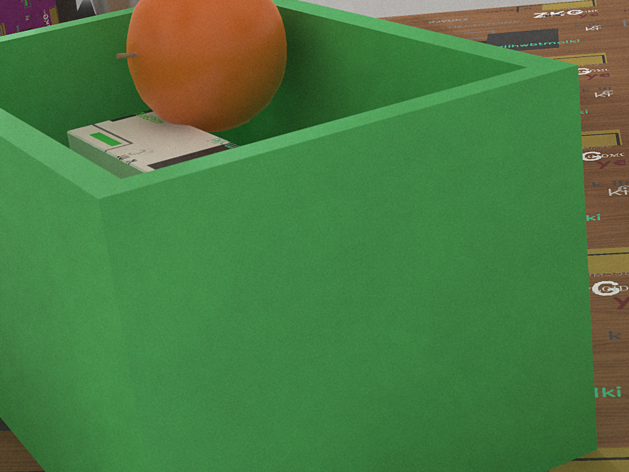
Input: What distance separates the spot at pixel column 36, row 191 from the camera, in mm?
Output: About 514 millimetres
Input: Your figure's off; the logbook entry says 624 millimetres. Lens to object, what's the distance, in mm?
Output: 624 millimetres
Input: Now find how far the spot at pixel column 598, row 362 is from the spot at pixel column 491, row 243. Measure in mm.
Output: About 196 millimetres
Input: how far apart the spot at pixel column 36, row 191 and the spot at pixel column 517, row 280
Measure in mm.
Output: About 231 millimetres
